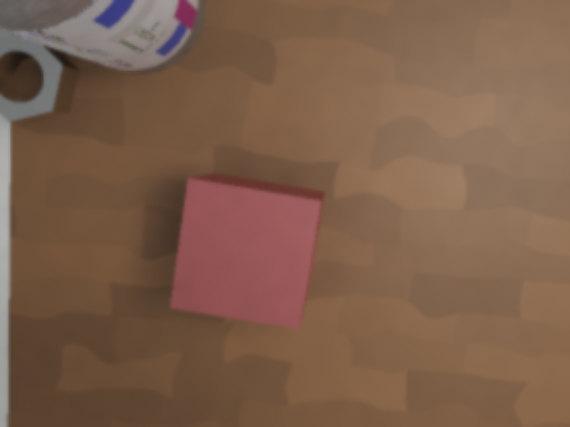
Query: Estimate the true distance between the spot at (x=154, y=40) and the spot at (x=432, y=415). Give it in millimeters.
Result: 199 millimetres.
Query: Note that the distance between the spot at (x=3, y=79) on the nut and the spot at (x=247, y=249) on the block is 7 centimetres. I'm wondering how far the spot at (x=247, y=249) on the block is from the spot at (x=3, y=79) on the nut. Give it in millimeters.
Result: 70 millimetres.
